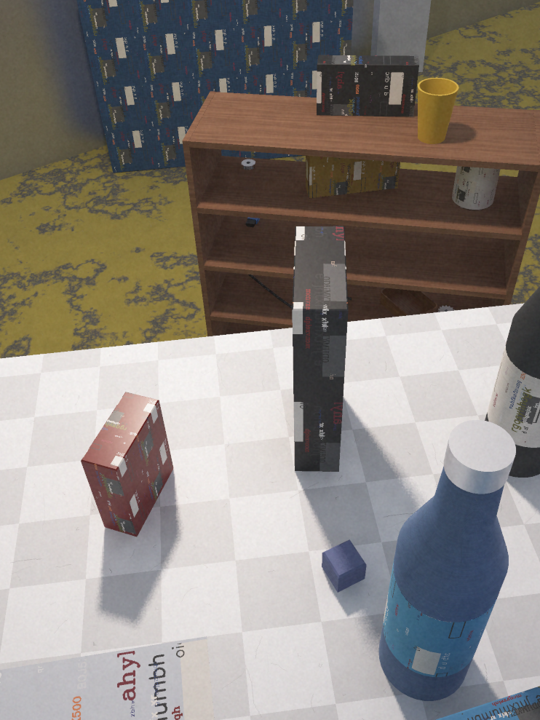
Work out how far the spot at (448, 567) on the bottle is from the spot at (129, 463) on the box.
about 0.249 m
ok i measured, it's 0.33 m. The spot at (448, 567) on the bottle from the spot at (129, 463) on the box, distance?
0.33 m
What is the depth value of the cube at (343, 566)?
about 0.686 m
